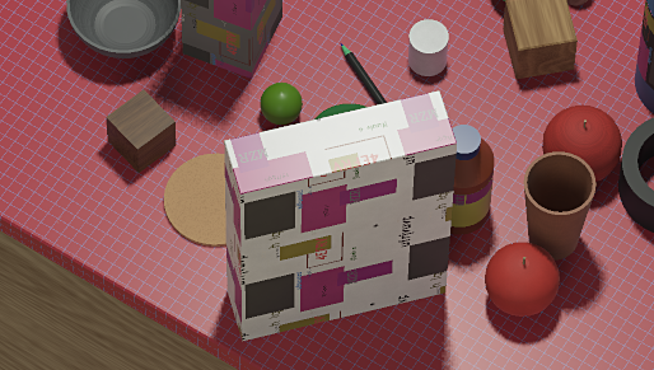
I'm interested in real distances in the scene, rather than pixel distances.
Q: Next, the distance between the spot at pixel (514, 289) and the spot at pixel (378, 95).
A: 0.26 meters
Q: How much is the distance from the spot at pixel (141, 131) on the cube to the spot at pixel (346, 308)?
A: 0.25 meters
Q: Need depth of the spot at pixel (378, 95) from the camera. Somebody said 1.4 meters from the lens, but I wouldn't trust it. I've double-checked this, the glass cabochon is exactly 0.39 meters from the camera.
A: 4.12 meters
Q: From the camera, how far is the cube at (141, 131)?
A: 4.05 meters
